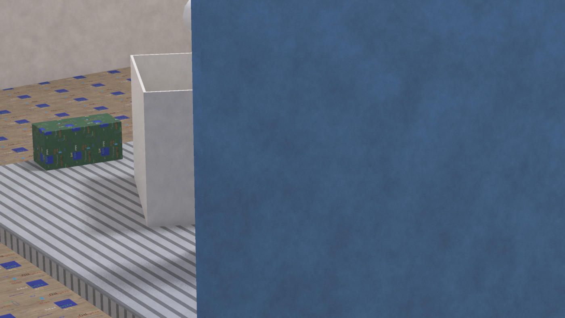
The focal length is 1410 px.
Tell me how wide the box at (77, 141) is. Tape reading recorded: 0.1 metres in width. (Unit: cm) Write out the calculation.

Physical size ≈ 10.0 cm (from the question)
There's nothing to calculate: the width is 10.0 cm.
